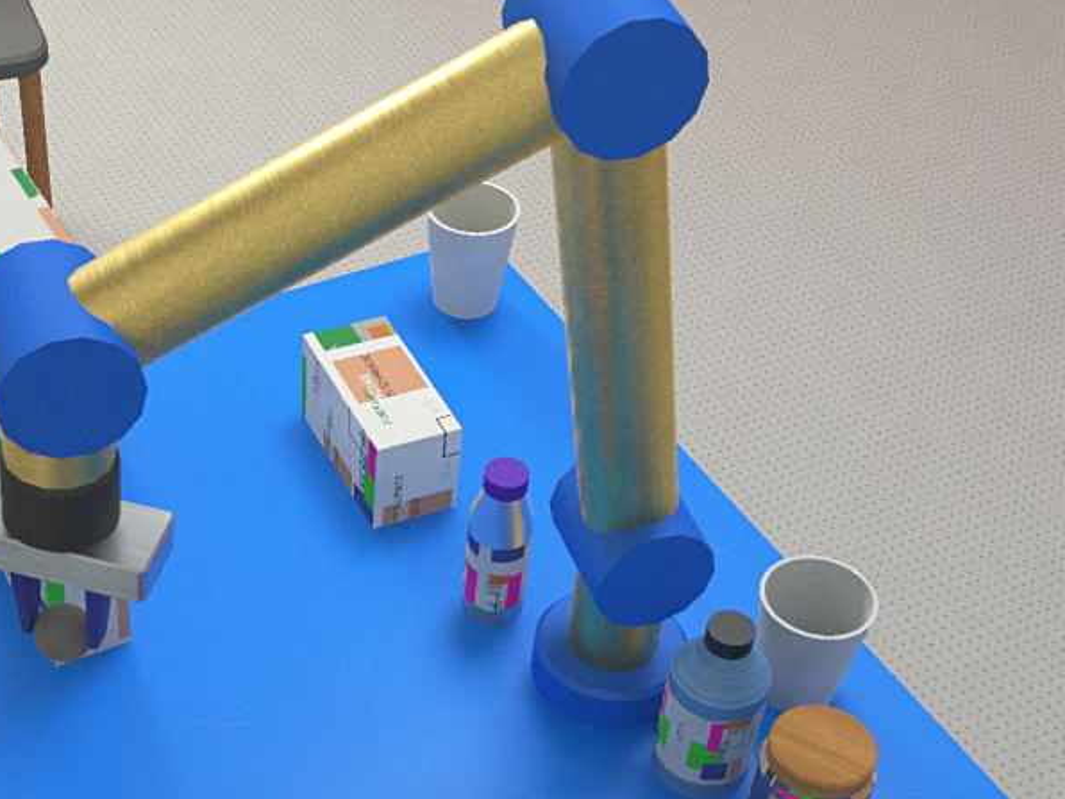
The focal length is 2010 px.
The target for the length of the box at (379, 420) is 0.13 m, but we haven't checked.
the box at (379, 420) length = 0.16 m
